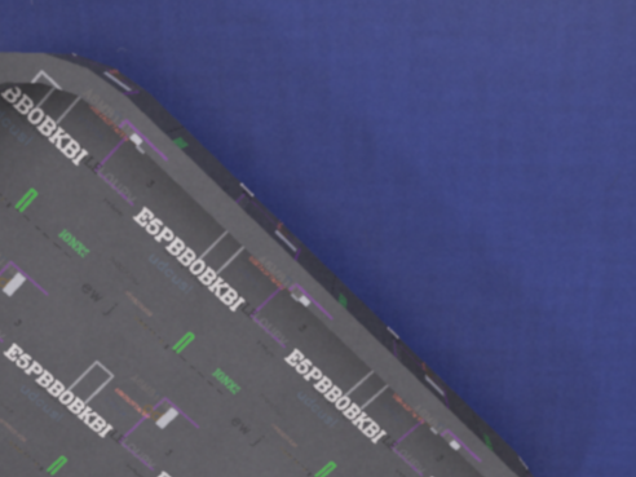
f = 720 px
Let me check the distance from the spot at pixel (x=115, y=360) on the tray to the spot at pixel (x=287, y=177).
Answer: 8.5 cm
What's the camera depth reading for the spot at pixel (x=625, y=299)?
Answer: 22.8 cm
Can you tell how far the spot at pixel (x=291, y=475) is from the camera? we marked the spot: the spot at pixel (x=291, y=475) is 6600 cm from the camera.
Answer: Roughly 25 cm. The 6600 cm figure must have the wrong number or unit.
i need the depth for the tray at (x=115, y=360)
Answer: 24.4 cm
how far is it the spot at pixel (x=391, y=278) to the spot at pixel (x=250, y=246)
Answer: 5 cm
